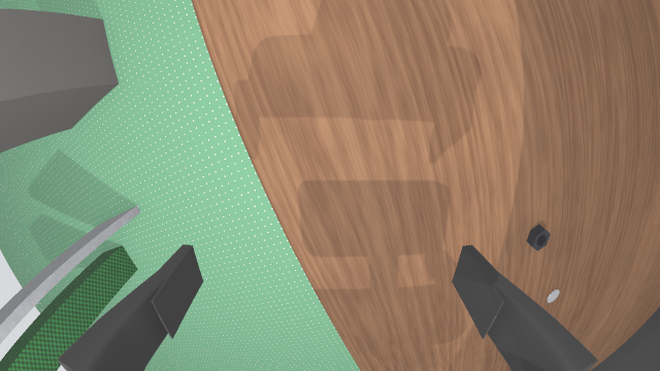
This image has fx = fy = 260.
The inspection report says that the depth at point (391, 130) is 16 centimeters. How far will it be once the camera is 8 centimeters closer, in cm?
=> 8 centimeters
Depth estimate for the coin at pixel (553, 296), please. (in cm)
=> approx. 21.6 centimeters
